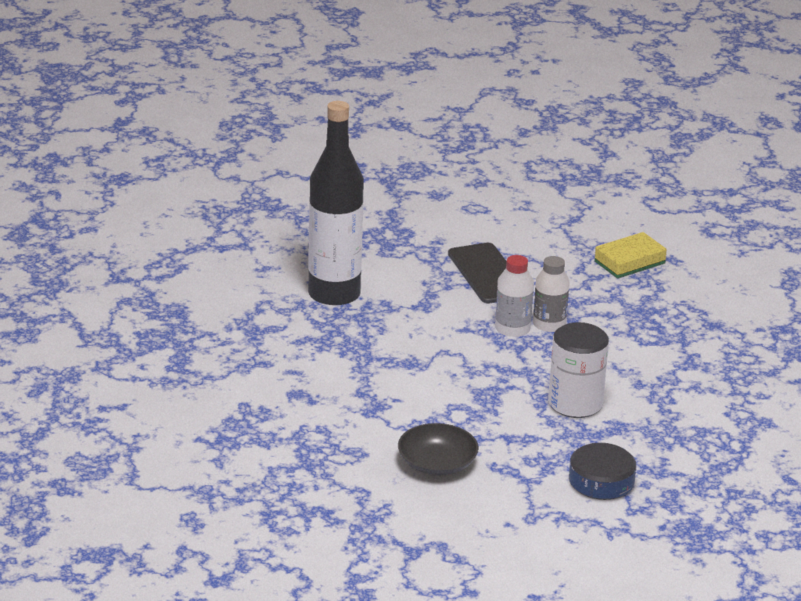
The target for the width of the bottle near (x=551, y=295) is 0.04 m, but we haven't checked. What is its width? 0.05 m.
